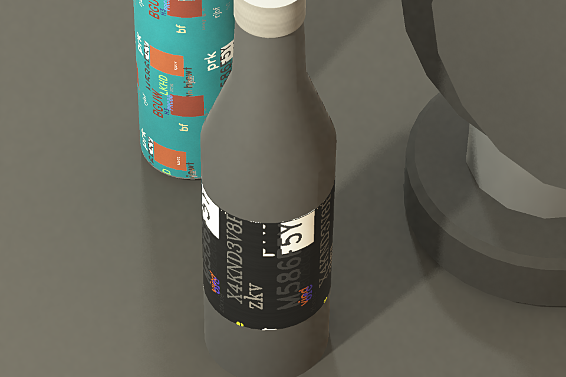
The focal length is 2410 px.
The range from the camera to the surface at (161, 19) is 114.4 cm.
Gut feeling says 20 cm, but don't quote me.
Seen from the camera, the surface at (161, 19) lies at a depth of 114.4 cm.
